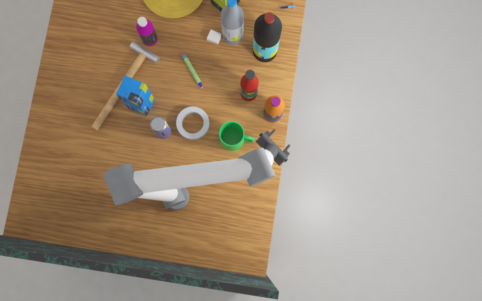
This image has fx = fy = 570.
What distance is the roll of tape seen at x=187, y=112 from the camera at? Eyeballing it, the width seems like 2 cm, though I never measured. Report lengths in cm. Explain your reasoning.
Real span: about 11.3 cm
Edges: (176, 123), (209, 123)
Span in pixels = 209 - 176 = 33 px
Depth = focal length * real span / span in pixels = 570 * 11.3 / 33 = 195.2 cm
